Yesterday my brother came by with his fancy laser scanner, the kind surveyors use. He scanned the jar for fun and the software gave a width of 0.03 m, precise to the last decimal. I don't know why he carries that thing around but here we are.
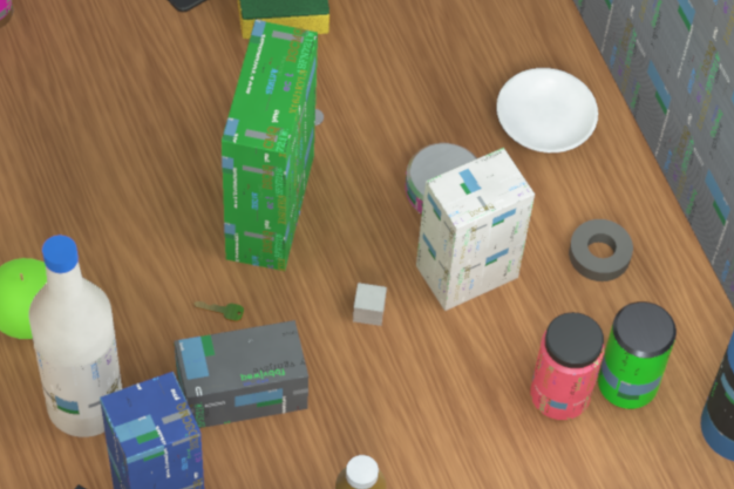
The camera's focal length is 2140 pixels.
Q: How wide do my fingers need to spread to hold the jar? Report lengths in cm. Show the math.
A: Actual size = 3.0 cm (your figure)
There's nothing to calculate: the width is 3.0 cm.
